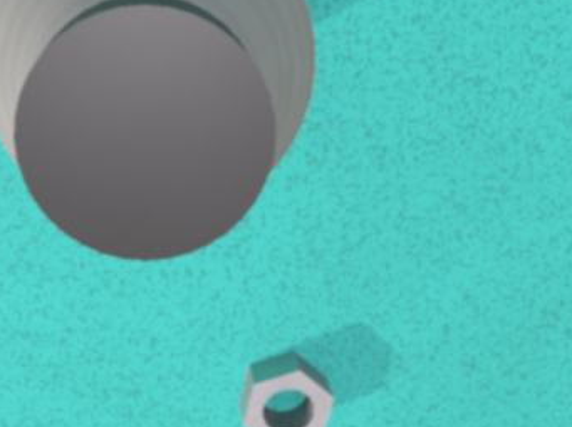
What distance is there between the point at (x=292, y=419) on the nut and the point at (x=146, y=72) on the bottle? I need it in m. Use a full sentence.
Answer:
In the real scene, the point at (x=292, y=419) on the nut and the point at (x=146, y=72) on the bottle are separated by 0.209 m, point to point.
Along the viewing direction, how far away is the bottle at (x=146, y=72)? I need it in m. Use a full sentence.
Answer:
The bottle at (x=146, y=72) has a depth from the camera of 0.099 m.
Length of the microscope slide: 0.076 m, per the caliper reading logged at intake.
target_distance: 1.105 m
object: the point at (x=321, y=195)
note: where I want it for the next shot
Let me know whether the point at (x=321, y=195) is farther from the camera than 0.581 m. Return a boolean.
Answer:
False
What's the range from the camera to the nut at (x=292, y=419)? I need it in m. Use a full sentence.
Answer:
The distance from the camera to the nut at (x=292, y=419) is 0.29 m.
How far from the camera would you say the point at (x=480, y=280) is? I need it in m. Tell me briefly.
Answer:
The point at (x=480, y=280) is at a depth of 0.289 m.
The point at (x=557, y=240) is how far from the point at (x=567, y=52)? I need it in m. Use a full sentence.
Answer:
The Euclidean distance from the point at (x=567, y=52) to the point at (x=557, y=240) measures 0.058 m.
